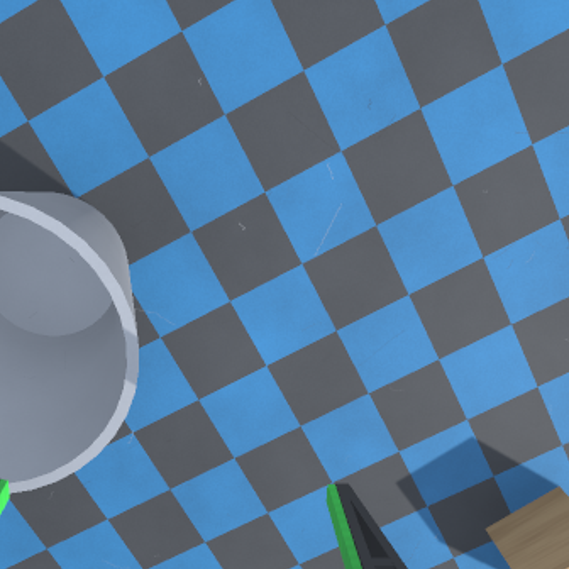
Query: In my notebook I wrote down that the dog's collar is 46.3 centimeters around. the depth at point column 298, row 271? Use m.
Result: The z-distance from the camera to point column 298, row 271 is 0.23 metres.
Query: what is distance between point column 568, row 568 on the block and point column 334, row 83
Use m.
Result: A straight line from point column 568, row 568 on the block to point column 334, row 83 would be 0.193 metres long.
